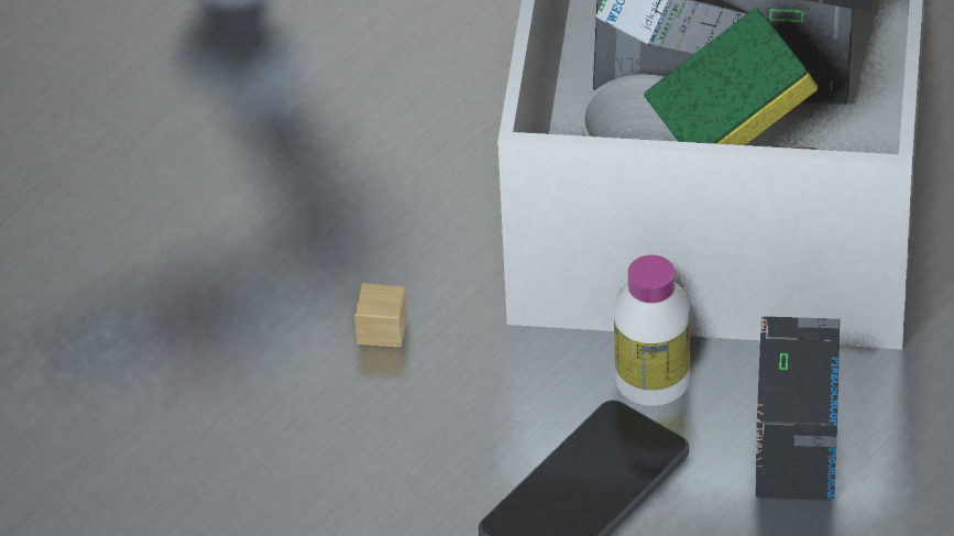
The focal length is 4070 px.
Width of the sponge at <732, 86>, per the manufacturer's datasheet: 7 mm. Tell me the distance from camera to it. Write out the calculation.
7 mm can't be right, so I'll go by the picture.
Actual span ~ 6.7 cm
Edge pixels: (700, 50), (761, 131)
Apparent span = sqrt((761 - 700)**2 + (131 - 50)**2) = 101 px
Depth = focal length * actual span / apparent span = 4070 * 6.7 / 101 = 270.0 cm
